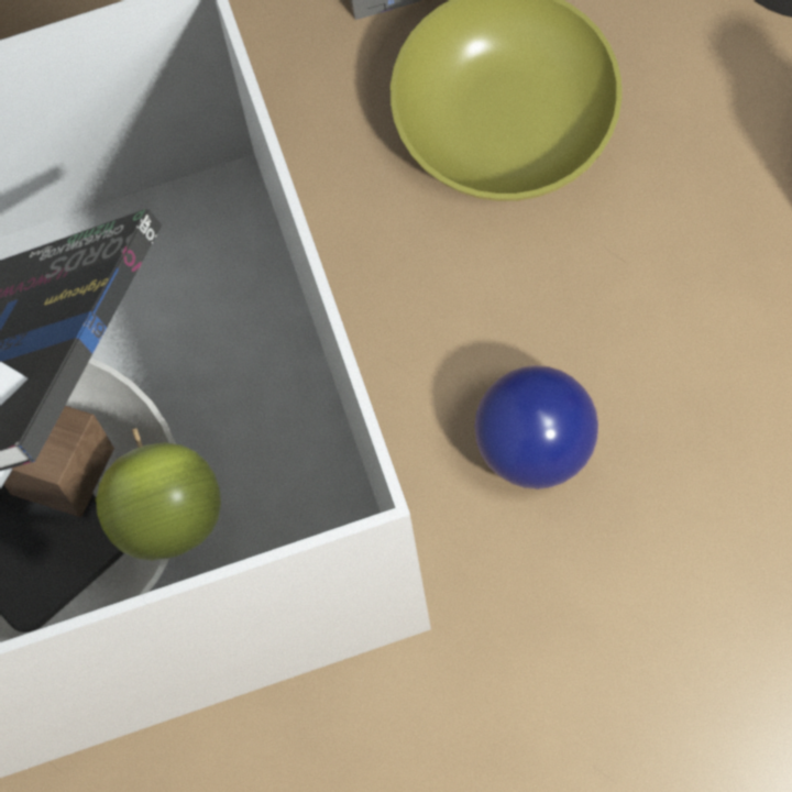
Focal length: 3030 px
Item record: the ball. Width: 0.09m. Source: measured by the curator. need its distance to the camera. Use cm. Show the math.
Real size = 9.0 cm (your figure)
Opposite edges: (493, 470), (580, 383)
Size in pixels = √((580 - 493)² + (470 - 383)²) = 123 px
Depth = focal length · real size / size in pixels = 3030 · 9.0 / 123 = 221.7 cm
